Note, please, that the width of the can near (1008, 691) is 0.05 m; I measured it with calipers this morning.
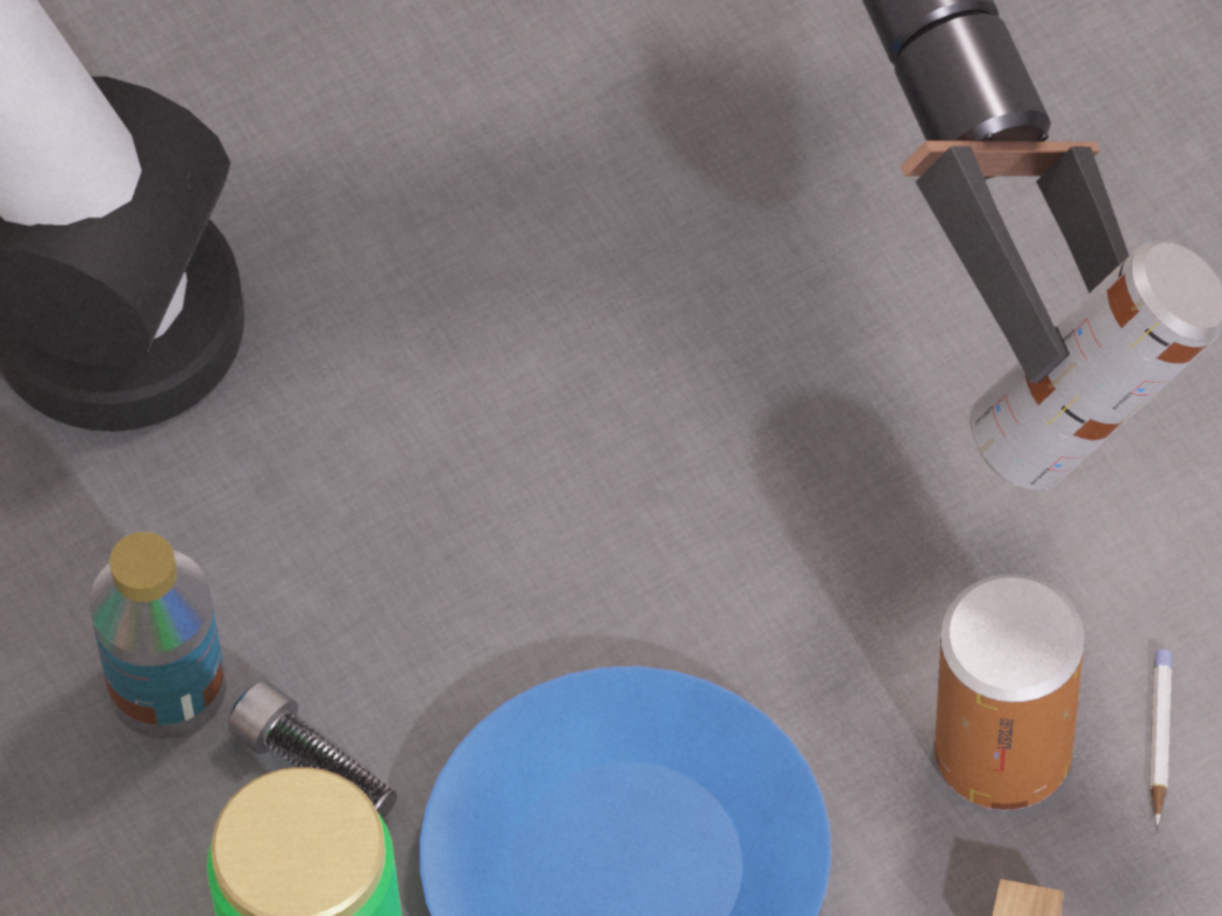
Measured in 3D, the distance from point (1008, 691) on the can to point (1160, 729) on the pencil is 0.11 m.
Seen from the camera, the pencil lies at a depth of 2.09 m.
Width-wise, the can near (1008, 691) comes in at 0.05 m.
